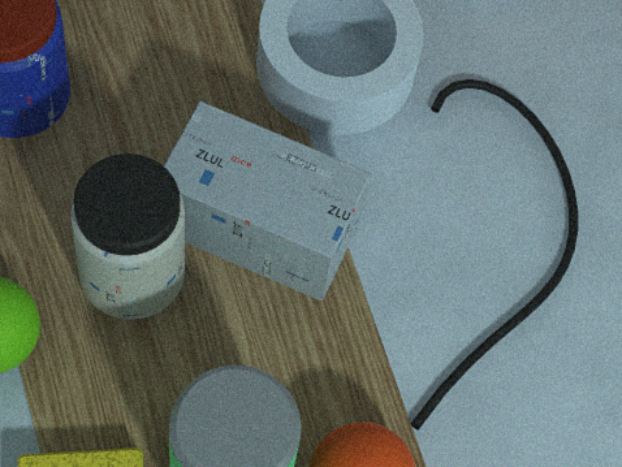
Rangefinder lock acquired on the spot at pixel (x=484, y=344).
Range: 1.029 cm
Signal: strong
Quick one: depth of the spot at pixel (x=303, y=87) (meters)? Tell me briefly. Close to 1.052 metres.
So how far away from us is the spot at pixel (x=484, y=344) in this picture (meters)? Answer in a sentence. 1.029 cm can't be right. It looks like about 1.029 metres.
